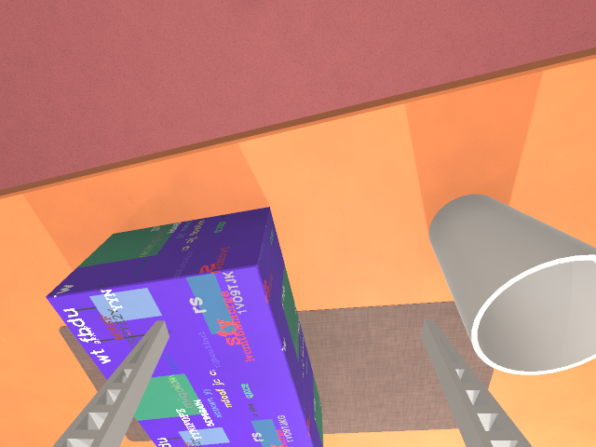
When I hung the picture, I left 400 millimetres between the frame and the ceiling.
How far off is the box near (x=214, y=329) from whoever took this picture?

197 millimetres

